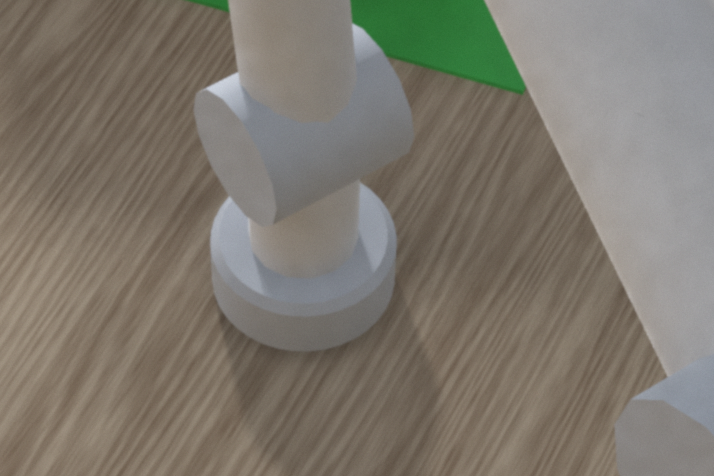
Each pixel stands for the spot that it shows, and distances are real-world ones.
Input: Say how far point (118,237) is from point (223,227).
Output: 0.064 meters
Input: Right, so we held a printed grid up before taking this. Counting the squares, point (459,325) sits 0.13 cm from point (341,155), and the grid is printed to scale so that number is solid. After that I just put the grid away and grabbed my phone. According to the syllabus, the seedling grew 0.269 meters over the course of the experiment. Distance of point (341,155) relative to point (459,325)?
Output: About 0.133 meters, going by the photo. Is 0.13 cm a typo?
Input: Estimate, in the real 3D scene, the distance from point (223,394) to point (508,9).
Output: 0.489 meters
